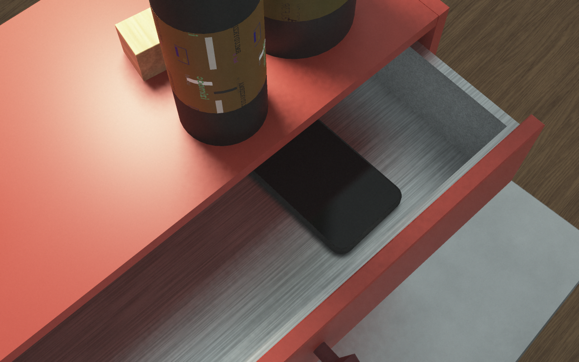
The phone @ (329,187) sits 553 mm from the camera.
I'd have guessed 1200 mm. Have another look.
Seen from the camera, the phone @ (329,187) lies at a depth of 553 mm.
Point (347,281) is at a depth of 440 mm.
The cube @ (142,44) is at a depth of 467 mm.
